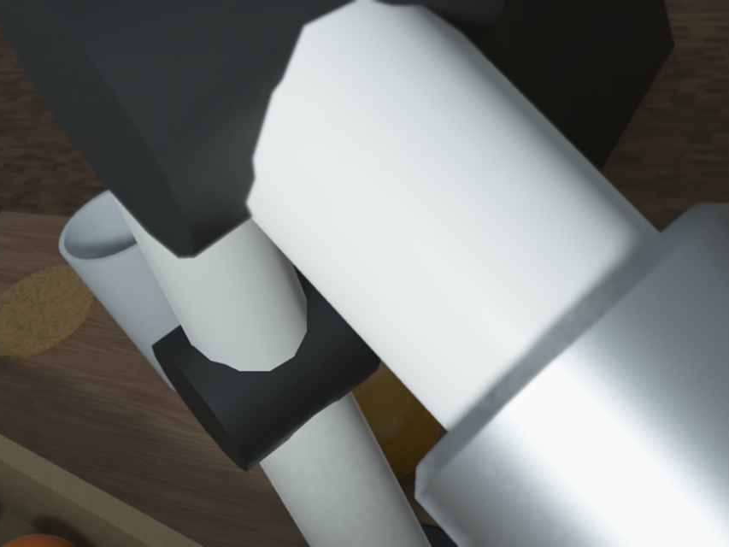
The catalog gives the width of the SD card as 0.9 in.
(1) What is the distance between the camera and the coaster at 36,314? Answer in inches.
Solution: 33.5 in.
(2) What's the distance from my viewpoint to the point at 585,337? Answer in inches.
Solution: 6.3 in.
